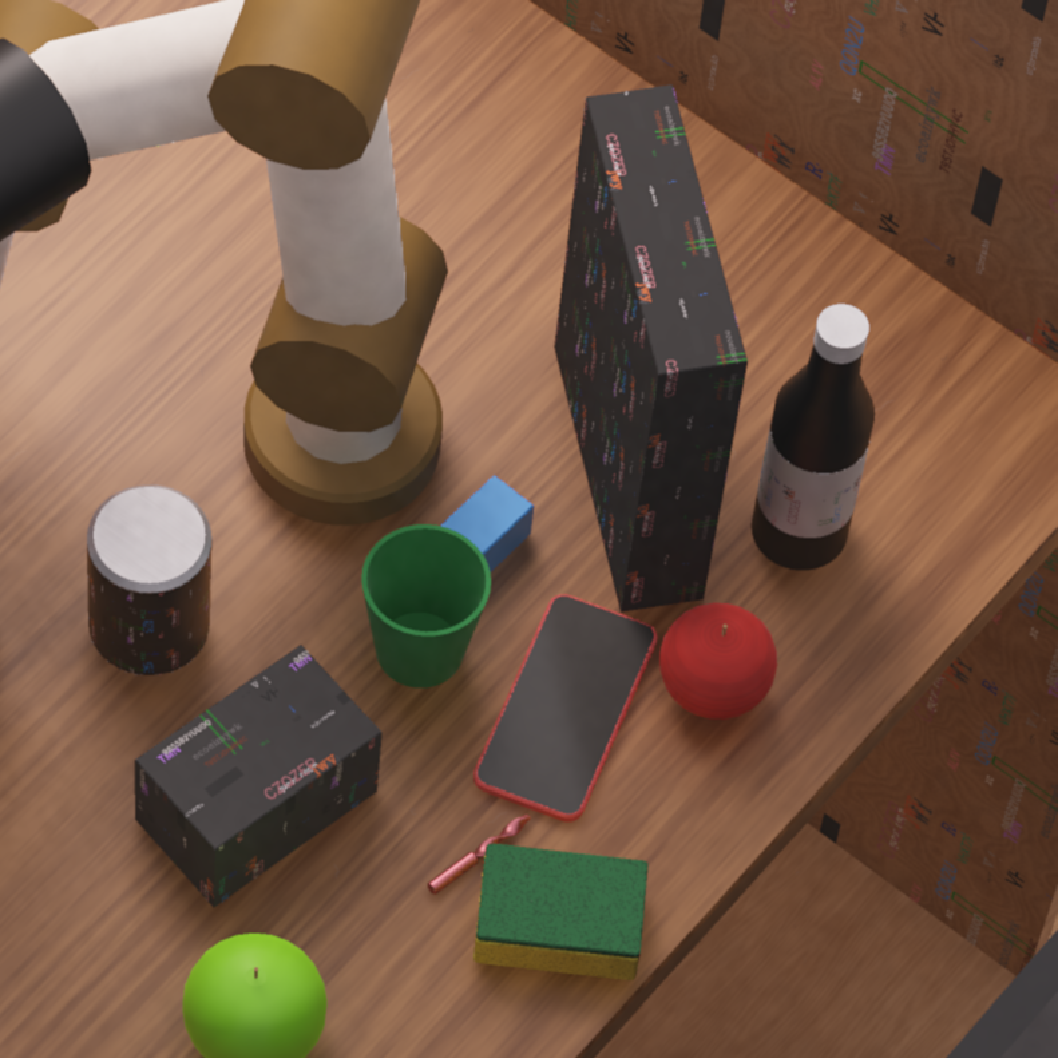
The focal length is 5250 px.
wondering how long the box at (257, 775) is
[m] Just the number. 0.14
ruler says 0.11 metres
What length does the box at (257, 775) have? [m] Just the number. 0.11
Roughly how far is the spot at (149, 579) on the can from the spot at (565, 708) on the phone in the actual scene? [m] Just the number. 0.21
